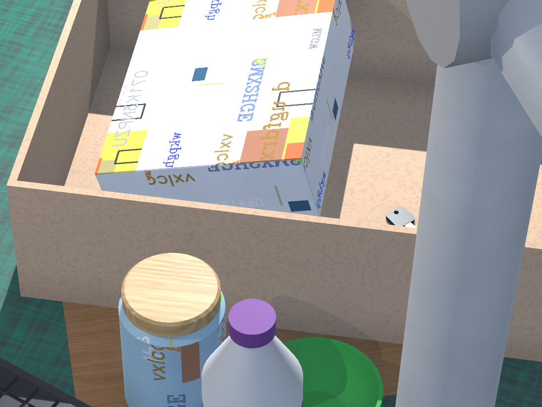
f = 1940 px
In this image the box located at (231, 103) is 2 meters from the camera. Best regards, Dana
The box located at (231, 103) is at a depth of 2 meters.
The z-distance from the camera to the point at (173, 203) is 1.87 meters.
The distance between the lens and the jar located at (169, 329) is 1.77 meters.
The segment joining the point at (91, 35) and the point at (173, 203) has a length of 0.36 meters.
